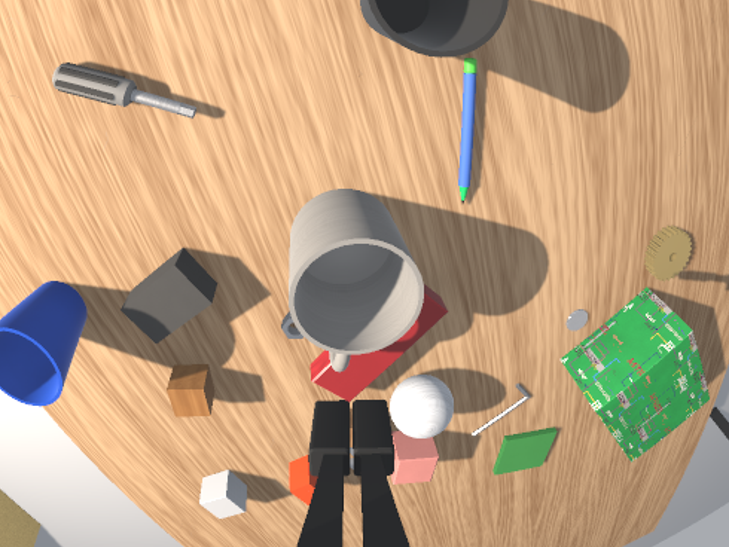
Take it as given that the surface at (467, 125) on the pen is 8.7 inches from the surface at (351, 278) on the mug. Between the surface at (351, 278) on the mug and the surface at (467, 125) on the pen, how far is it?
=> 8.7 inches.
